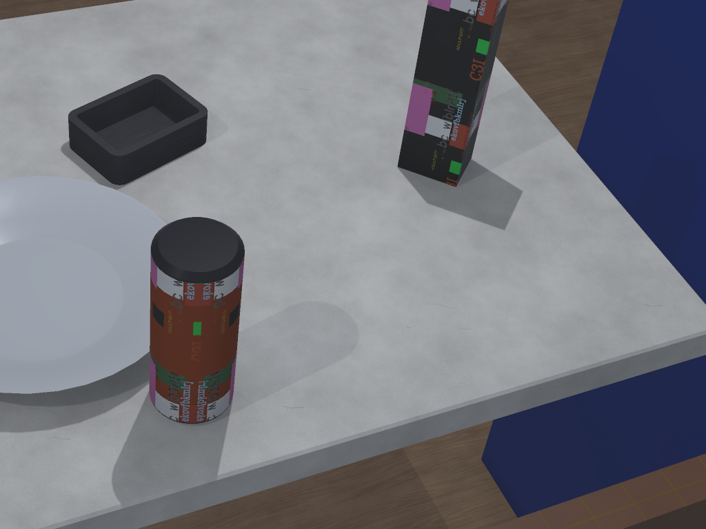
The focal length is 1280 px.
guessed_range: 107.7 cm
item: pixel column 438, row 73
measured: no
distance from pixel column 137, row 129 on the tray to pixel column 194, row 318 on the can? 30.8 cm.
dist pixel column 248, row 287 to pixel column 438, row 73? 20.9 cm.
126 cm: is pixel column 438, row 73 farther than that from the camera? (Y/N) N.
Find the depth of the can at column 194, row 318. 73 cm.
